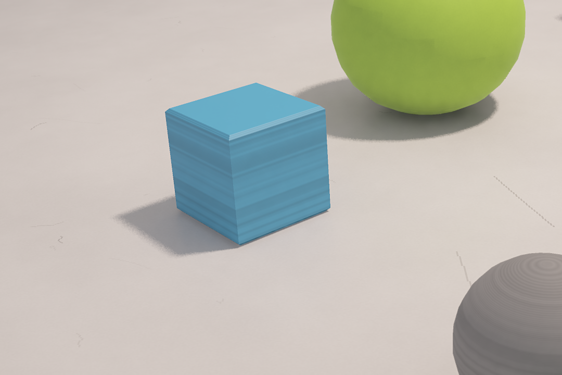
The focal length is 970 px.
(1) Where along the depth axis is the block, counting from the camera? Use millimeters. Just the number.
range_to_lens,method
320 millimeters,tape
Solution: 320
